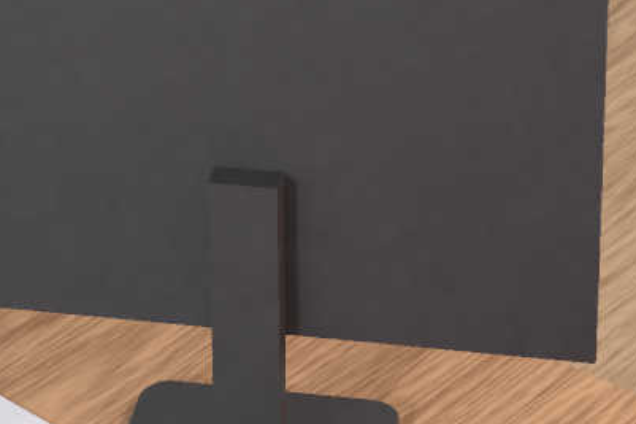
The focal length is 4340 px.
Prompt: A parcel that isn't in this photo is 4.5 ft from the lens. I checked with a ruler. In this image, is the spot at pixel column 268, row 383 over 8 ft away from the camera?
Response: Yes

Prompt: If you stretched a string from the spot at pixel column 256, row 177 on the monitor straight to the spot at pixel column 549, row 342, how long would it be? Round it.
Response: Roughly 1 ft

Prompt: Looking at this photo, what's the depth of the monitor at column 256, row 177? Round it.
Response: Roughly 11 ft

